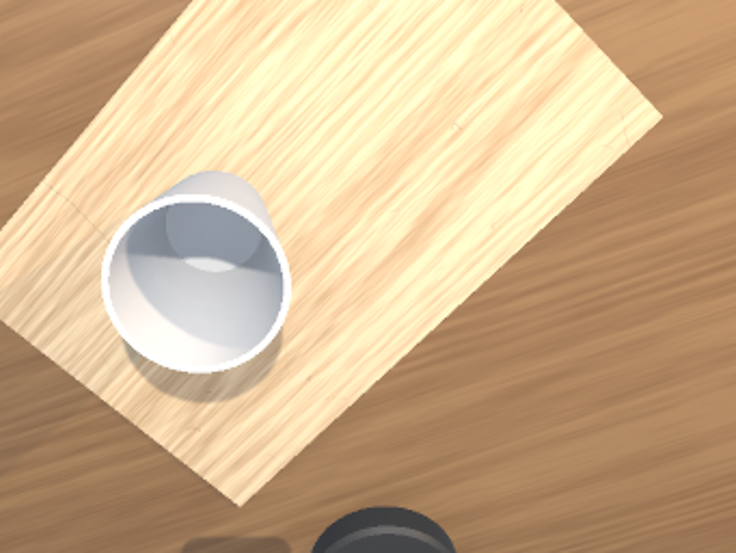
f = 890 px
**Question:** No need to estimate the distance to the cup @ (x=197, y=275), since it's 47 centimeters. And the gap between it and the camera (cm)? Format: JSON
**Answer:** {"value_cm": 47}

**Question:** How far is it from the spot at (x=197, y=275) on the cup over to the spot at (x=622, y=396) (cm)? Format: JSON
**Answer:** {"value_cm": 26}

